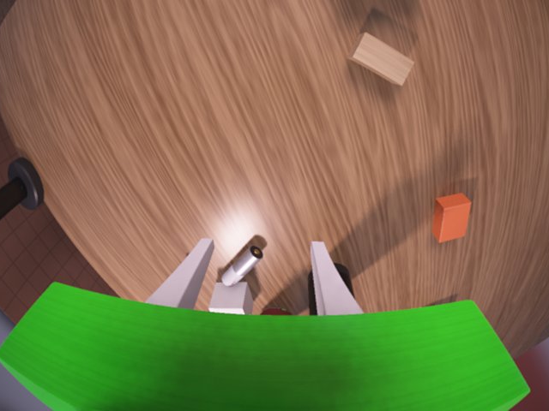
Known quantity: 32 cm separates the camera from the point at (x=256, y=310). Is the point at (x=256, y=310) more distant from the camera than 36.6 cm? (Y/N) N
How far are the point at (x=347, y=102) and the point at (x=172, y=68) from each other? Straight line: 14 cm.
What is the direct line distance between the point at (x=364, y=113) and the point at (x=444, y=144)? Straight line: 8.3 cm.
